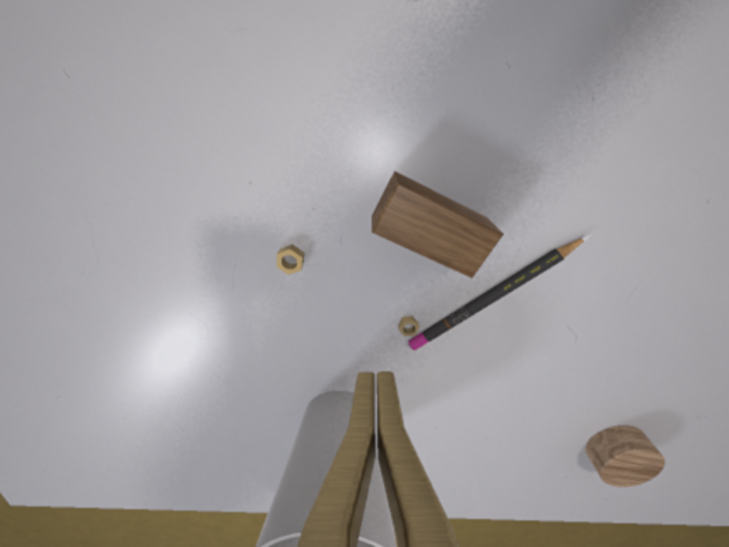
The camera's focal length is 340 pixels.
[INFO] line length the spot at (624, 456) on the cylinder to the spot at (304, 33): 37.8 centimeters
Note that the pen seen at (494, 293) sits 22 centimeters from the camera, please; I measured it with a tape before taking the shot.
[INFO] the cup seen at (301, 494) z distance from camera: 19.5 centimeters
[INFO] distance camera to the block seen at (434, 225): 17.6 centimeters
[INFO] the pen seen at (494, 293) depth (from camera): 22 centimeters
